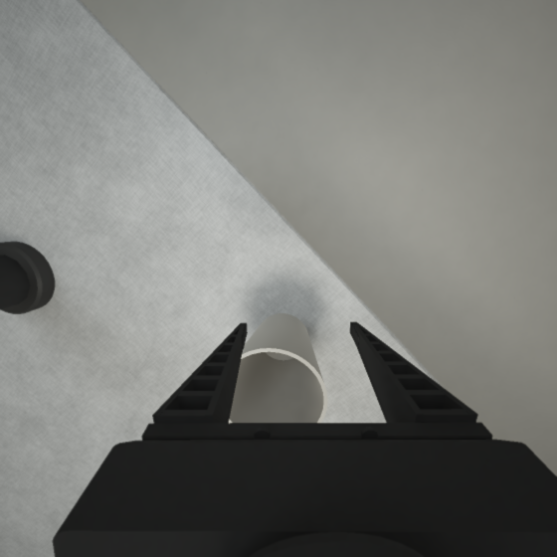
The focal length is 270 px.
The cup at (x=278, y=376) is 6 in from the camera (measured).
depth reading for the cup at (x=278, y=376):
6 in
